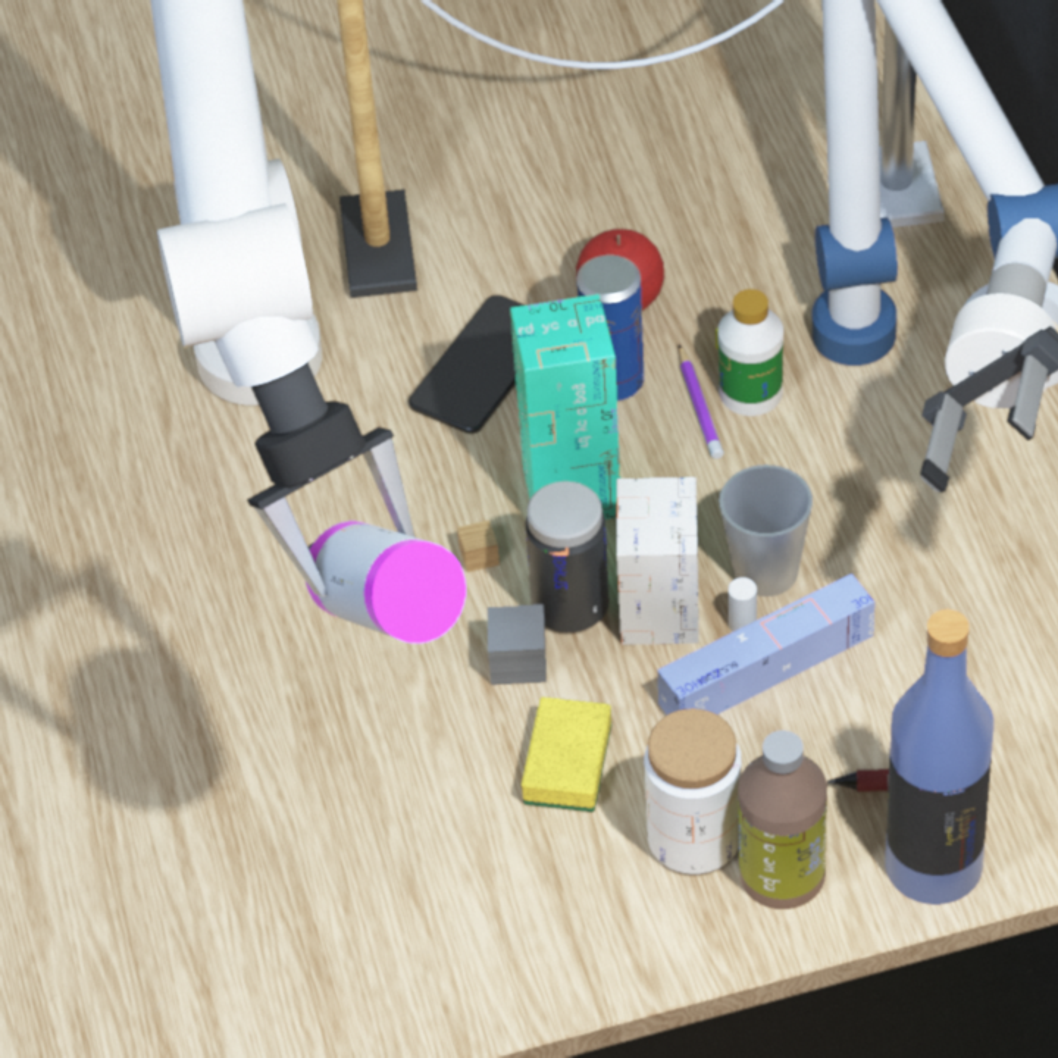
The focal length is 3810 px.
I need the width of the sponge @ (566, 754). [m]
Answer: 0.06 meters
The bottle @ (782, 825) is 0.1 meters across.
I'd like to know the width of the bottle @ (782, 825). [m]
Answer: 0.1 meters
